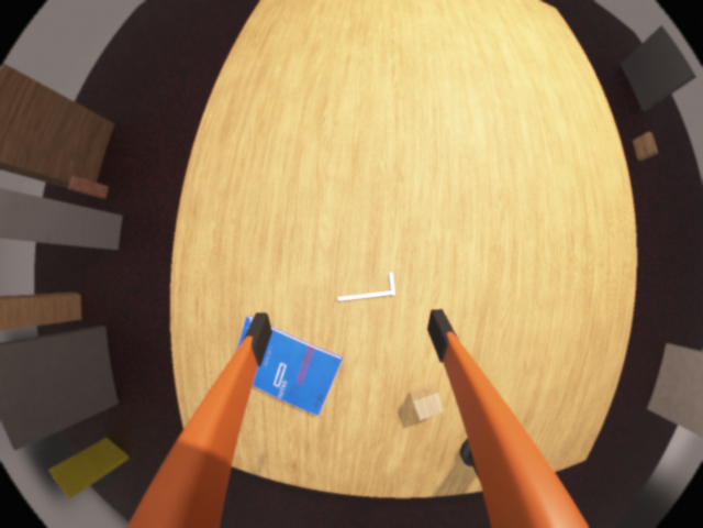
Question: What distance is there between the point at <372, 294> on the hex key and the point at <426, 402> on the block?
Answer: 19 cm

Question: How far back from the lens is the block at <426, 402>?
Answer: 32 cm

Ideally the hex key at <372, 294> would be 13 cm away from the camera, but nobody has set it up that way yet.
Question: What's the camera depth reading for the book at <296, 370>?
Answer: 37 cm

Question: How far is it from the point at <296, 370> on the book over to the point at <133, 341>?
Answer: 152 cm

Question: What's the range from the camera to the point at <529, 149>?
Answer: 36 cm

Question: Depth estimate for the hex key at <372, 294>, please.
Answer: 37 cm

